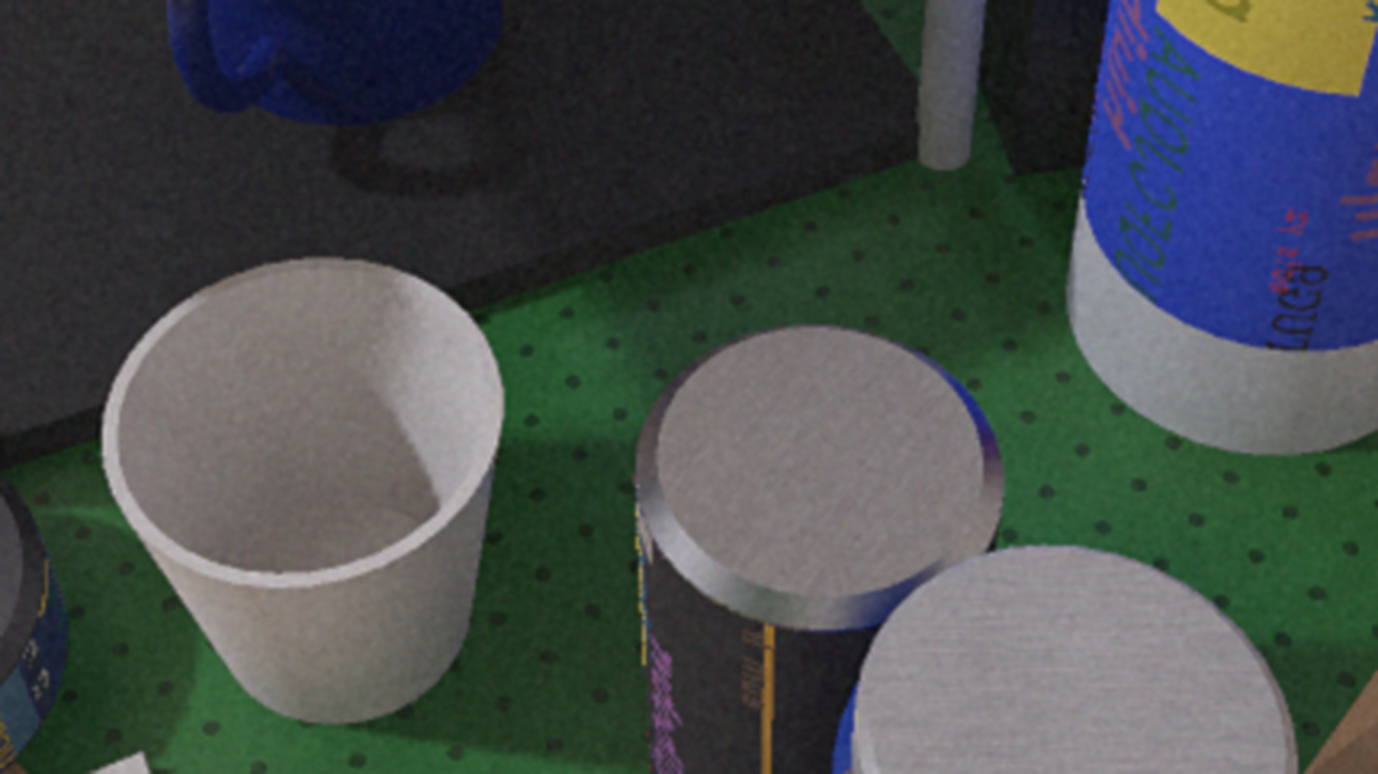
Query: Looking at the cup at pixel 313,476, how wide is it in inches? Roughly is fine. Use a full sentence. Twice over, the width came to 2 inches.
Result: The physical width of the cup at pixel 313,476 comes out to 2 inches.
